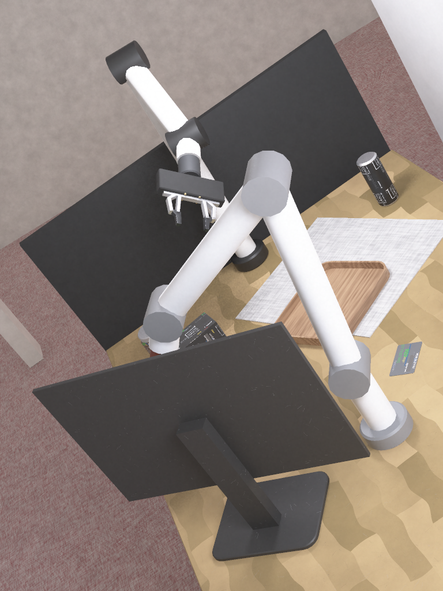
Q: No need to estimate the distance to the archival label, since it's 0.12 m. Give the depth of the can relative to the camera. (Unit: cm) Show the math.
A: Physical size ~ 13.9 cm
Edge pixels: (364, 154), (391, 204)
Size in pixels = sqrt((391 - 364)**2 + (204 - 154)**2) = 57 px
Focal length ~ 1000 px
Distance from the camera = focal length * physical size / size in pixels = 1000 * 13.9 / 57 = 243.9 cm
